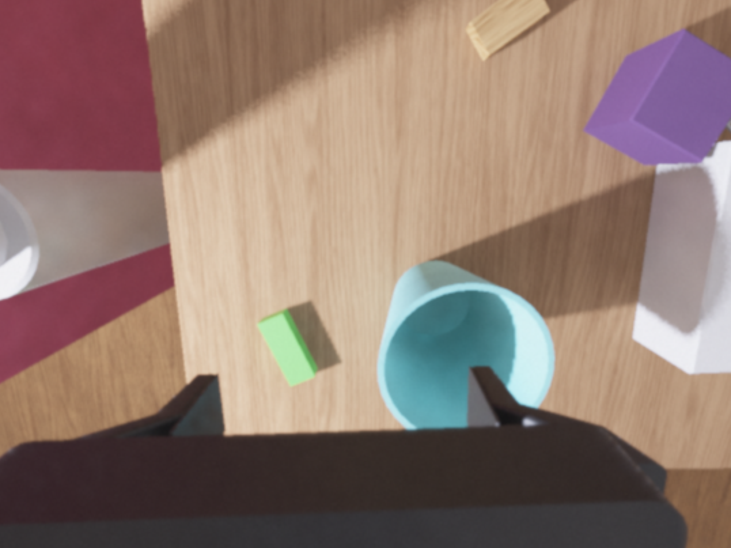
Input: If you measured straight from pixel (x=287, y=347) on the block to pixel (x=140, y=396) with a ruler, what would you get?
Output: 131.8 centimeters
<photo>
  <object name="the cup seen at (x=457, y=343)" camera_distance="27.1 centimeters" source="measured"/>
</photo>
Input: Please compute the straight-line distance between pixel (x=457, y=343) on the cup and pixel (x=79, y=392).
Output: 144.8 centimeters
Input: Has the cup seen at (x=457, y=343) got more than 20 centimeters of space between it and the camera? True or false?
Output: true
